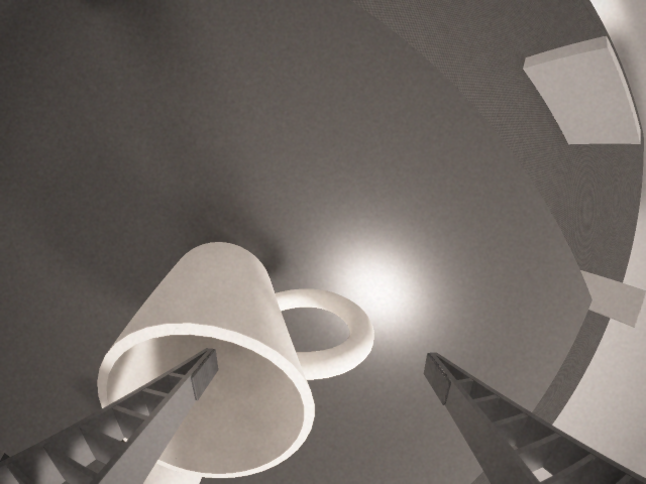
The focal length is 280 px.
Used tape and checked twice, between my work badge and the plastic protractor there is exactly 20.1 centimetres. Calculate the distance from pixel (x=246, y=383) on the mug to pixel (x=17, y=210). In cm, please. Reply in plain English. Measured point to point, pixel (x=246, y=383) on the mug and pixel (x=17, y=210) are 19.8 centimetres apart.
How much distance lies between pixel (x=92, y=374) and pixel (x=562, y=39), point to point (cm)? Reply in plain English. The straight-line distance between pixel (x=92, y=374) and pixel (x=562, y=39) is 272.7 centimetres.
